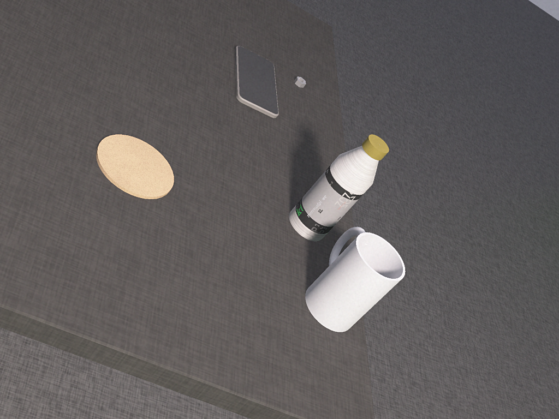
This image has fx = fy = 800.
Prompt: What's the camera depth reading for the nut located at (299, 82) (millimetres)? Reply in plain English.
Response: Estimated at 1271 mm.

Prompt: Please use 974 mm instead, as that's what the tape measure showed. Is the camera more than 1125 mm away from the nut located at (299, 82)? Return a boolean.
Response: False

